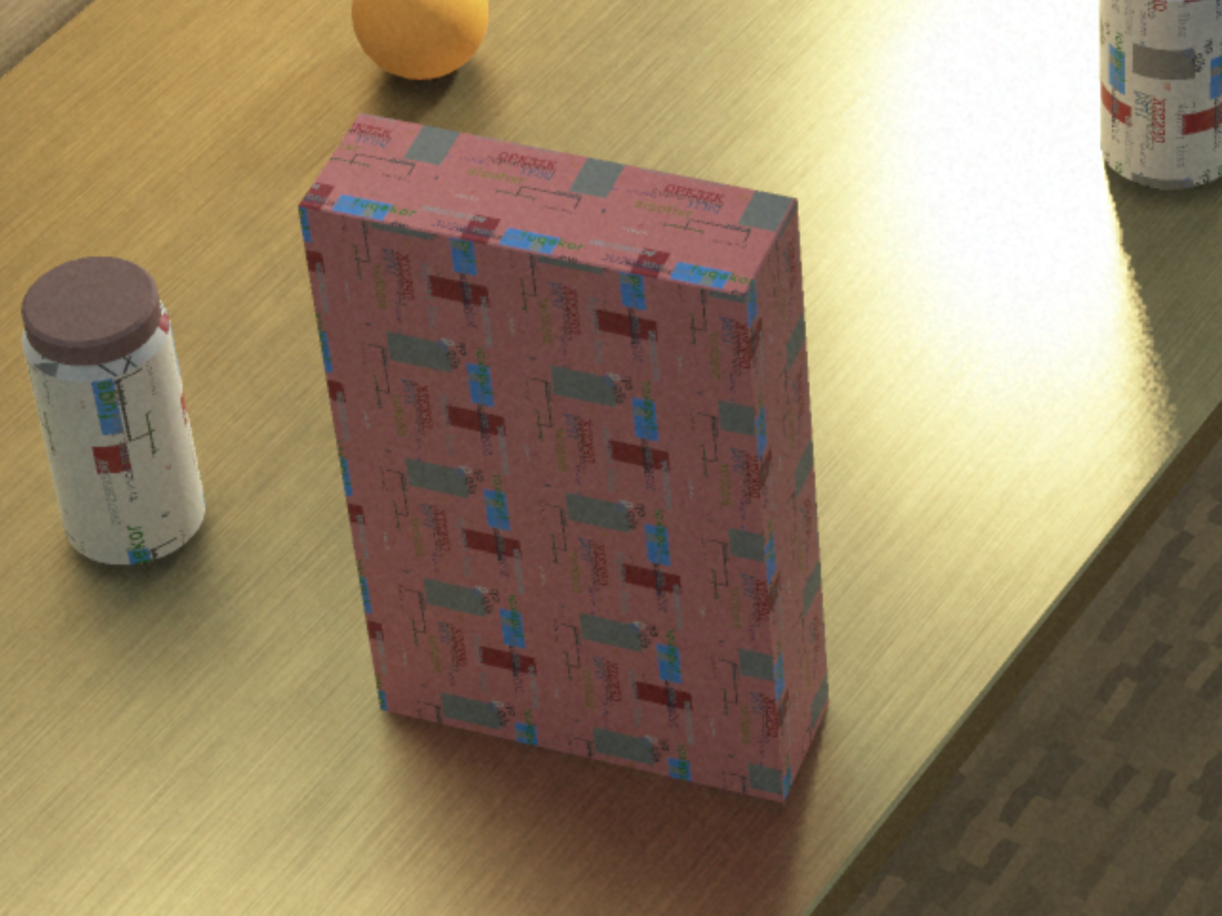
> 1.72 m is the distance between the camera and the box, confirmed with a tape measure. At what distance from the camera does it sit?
1.72 m
